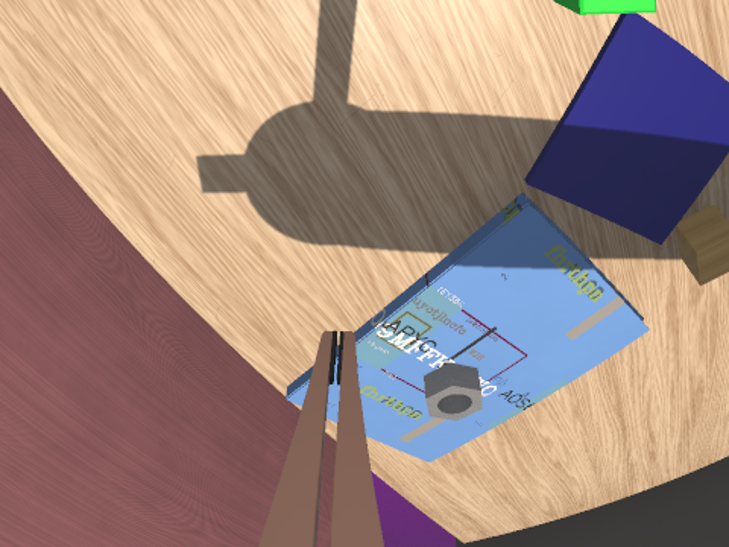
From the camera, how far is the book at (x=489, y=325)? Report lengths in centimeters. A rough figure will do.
31 centimetres
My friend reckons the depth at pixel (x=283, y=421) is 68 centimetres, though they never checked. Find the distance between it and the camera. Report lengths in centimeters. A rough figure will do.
72 centimetres
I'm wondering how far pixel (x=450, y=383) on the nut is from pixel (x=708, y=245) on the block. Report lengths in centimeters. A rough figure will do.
19 centimetres
